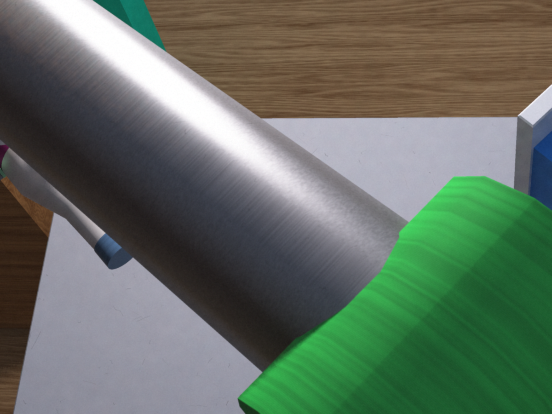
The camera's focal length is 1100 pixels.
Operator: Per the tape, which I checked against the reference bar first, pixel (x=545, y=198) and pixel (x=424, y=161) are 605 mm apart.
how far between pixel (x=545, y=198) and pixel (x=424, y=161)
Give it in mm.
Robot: 605 mm
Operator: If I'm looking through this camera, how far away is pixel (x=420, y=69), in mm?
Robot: 2424 mm
